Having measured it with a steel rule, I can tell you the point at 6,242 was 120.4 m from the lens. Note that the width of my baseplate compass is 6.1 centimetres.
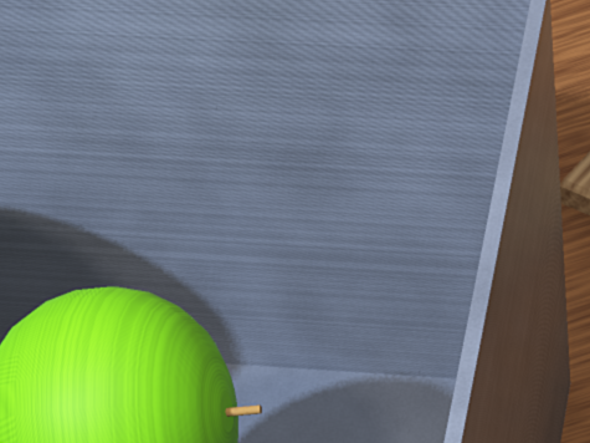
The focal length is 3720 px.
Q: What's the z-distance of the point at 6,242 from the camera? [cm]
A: It looks closer to 120.4 centimetres, so I'd double-check that 120.4 m.
